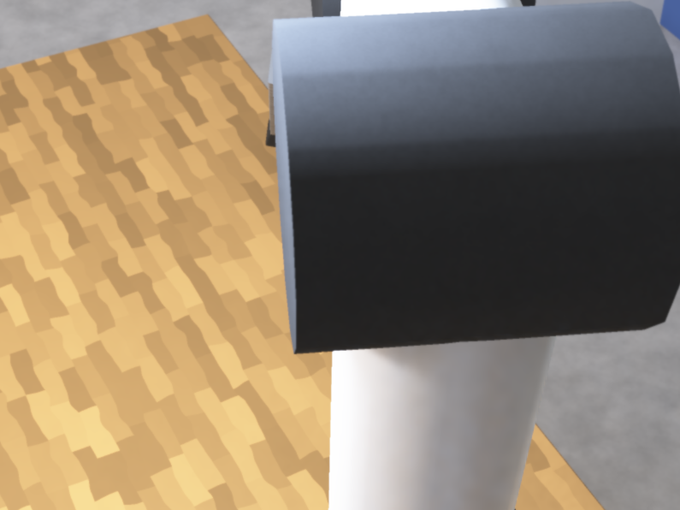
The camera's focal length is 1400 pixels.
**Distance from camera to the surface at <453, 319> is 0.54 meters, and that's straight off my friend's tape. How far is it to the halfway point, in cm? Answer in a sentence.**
That would be 27 cm.

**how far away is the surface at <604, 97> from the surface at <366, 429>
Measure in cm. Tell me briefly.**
21.7 cm

